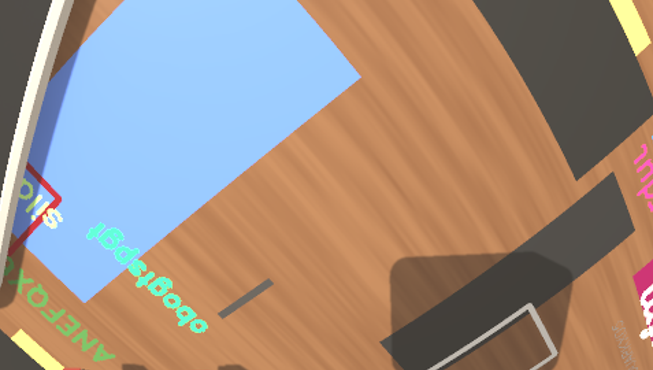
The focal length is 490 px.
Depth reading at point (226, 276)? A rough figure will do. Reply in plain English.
The camera is 12 centimeters from point (226, 276).
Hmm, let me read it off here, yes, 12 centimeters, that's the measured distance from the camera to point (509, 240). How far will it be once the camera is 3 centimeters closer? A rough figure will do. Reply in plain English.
It works out to 9 centimeters.
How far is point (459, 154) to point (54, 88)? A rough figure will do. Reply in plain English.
It comes to 9 centimeters.
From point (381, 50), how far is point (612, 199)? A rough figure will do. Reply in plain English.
It comes to 7 centimeters.
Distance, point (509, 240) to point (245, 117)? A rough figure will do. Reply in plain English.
7 centimeters
